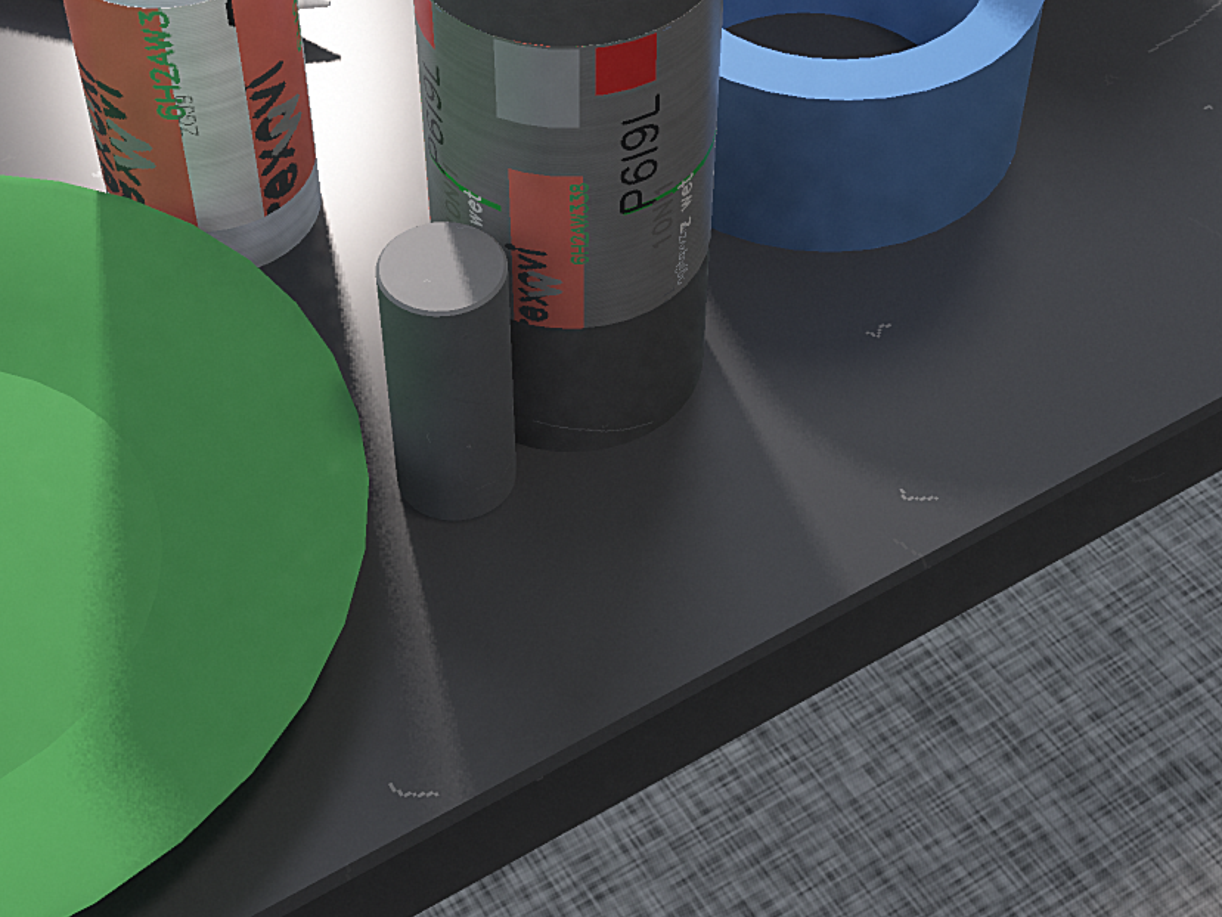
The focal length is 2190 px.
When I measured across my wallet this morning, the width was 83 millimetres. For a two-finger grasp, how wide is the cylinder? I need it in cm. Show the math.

Distance from the camera ≈ 43.9 cm
Edge pixels: (387, 376), (511, 365)
Apparent span = √((511 - 387)² + (376 - 365)²) = 124 px
Actual span = distance from the camera · apparent span / focal length = 43.9 · 124 / 2190 = 2.5 cm
